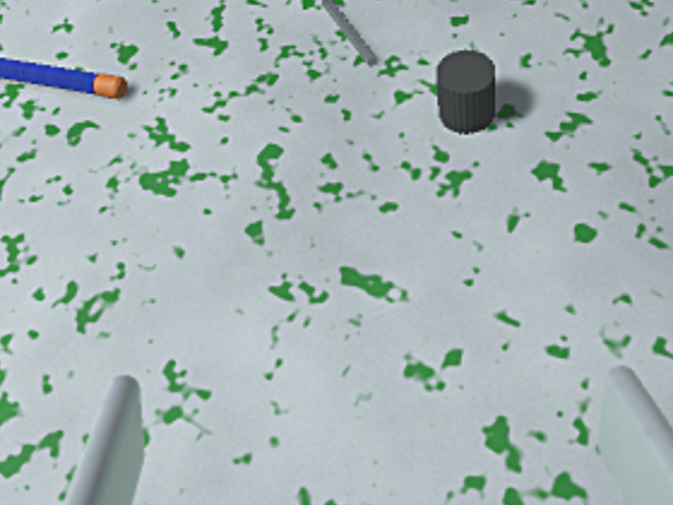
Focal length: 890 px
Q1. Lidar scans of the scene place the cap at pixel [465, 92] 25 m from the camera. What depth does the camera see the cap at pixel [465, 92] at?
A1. I think there's been a mix-up: it looks like 25.3 cm, not 25 m.

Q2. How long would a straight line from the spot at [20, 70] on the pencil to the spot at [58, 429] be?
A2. Approximately 13.1 cm.

